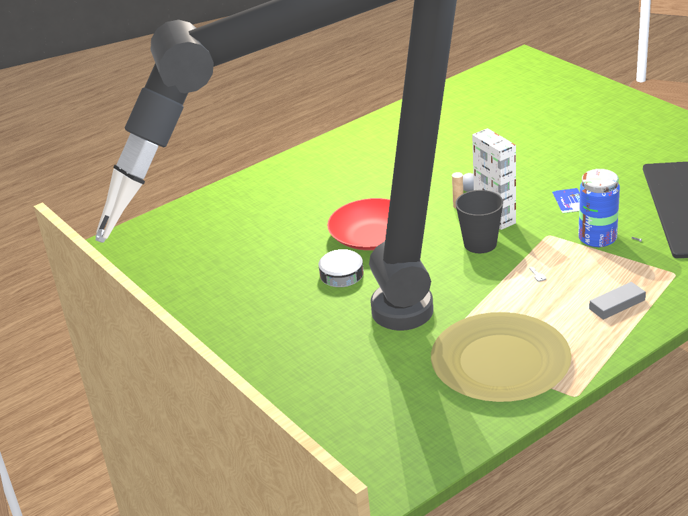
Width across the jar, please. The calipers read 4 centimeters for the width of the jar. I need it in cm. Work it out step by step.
True size ~ 4.0 cm (your figure)
No estimate is needed, so the answer is 4.0 cm.
